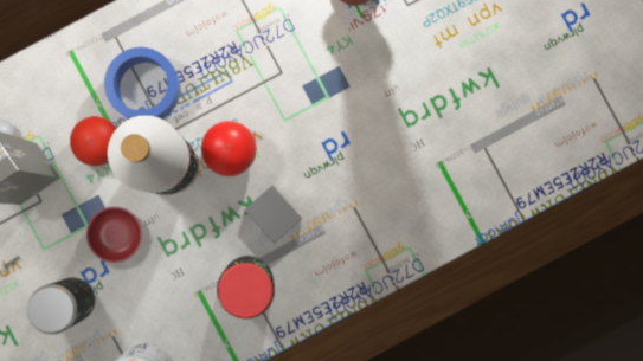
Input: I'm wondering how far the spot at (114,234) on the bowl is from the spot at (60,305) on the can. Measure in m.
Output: about 0.155 metres
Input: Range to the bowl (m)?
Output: about 1.149 metres
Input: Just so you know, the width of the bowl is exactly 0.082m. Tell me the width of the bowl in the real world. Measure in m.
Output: 0.082 metres
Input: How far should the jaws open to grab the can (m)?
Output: about 0.065 metres
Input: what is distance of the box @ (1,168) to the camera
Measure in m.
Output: about 1.002 metres
